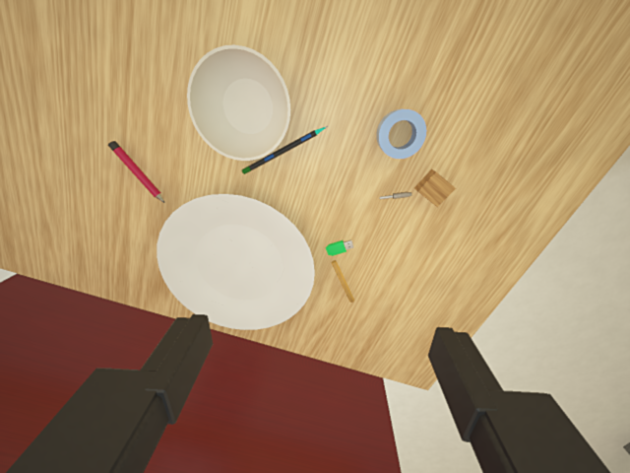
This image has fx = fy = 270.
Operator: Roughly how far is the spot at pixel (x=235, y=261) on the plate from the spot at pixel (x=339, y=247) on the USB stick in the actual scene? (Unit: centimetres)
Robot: 16.1 centimeters
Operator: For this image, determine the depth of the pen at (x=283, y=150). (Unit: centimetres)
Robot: 34.2 centimeters
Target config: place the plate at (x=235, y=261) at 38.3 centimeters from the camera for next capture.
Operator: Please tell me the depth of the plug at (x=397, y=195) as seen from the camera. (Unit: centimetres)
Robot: 35.9 centimeters
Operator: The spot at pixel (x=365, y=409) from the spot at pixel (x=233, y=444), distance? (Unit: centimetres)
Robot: 30.5 centimeters
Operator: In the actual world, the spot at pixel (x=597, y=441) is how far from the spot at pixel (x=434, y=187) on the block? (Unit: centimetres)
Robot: 268.5 centimeters
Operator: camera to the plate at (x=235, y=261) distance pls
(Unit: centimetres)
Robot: 42 centimeters
